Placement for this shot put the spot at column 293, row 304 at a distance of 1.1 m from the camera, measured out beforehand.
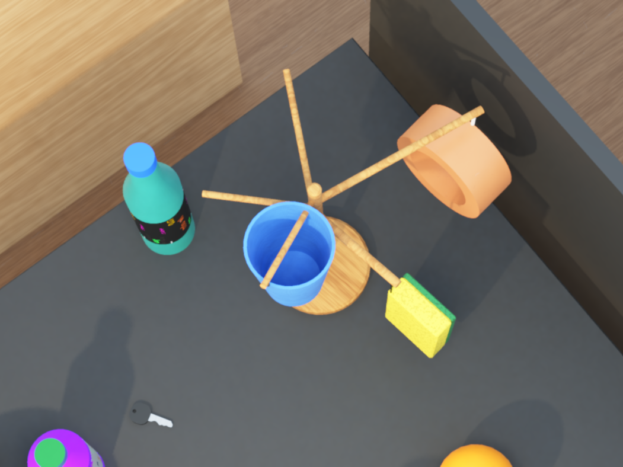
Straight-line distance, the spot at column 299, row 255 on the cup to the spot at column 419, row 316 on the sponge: 0.11 m.
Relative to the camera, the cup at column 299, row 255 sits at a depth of 1.12 m.
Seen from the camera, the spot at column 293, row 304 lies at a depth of 1.1 m.
